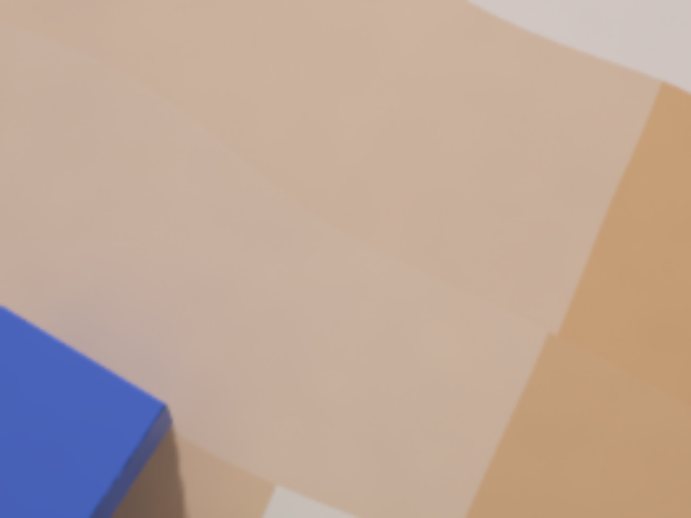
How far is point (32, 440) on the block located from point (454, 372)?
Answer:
84 mm.
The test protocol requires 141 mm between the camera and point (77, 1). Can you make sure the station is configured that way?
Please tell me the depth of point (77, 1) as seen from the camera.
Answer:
268 mm.
